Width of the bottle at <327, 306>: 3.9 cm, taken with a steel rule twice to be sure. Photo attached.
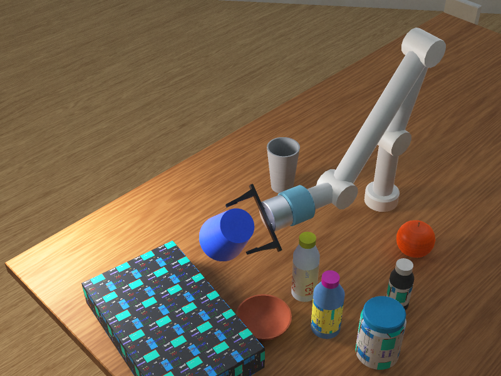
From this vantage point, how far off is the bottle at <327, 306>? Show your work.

Real size = 3.9 cm (your figure)
Edge pixels: (312, 303), (343, 305)
Size in the image = sqrt((343 - 312)**2 + (305 - 303)**2) = 31 px
Focal length ~ 680 px
Distance from the camera = focal length * real size / size in the image = 680 * 3.9 / 31 = 85.5 cm
